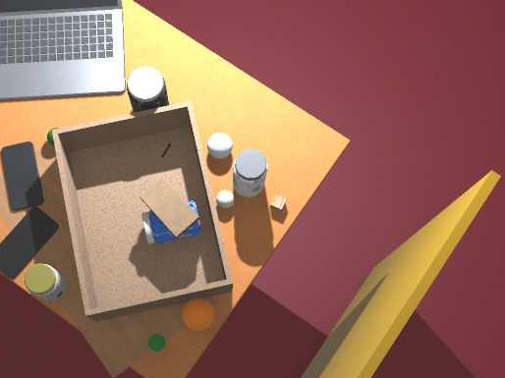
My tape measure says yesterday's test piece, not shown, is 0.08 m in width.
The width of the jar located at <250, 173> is 0.07 m.
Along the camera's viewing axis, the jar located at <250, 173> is 1.48 m out.
